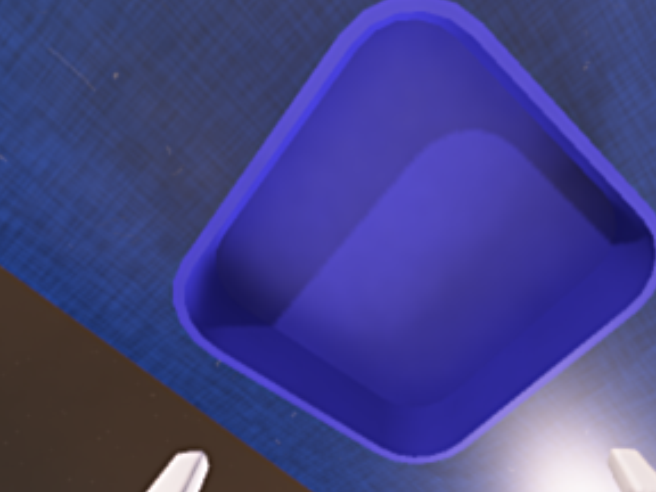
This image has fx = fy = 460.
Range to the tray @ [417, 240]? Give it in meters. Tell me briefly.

Approximately 0.268 m.

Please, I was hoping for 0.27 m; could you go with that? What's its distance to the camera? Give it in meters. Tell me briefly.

The camera is 0.268 m from the tray @ [417, 240].

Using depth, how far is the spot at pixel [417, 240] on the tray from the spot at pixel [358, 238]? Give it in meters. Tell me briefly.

Around 0.035 m, point to point.

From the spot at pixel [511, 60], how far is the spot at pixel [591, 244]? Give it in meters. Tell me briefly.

Around 0.13 m.

